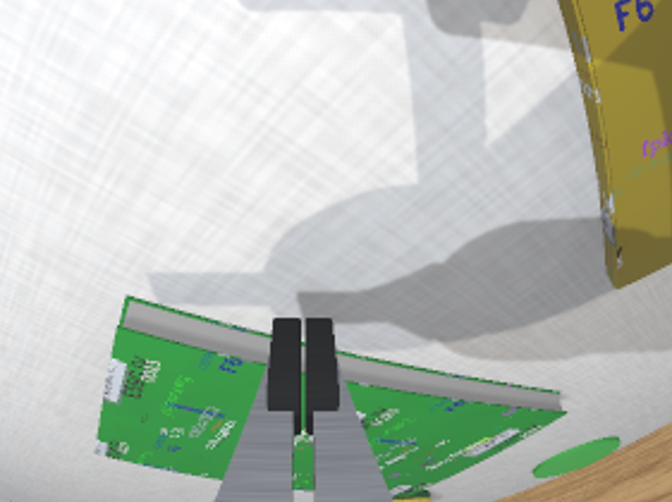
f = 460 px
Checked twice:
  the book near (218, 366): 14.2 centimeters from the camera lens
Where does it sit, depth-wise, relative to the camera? 14.2 centimeters.
